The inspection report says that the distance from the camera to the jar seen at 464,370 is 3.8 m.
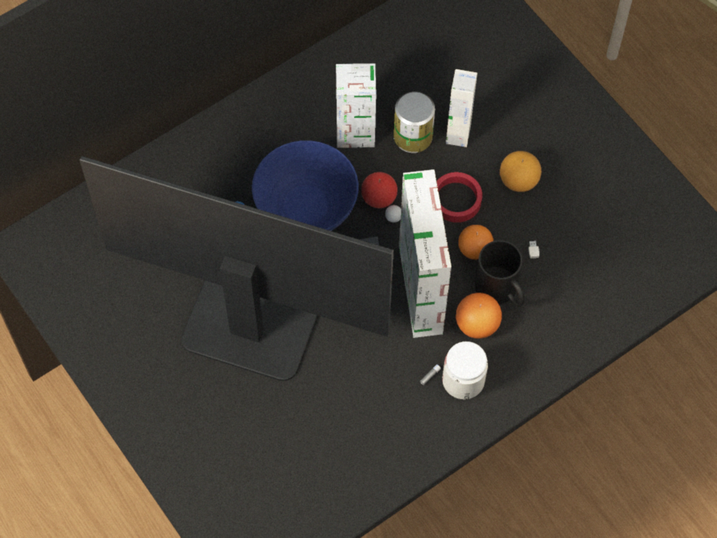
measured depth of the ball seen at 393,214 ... 4.1 m
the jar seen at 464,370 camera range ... 3.8 m
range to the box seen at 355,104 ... 4 m
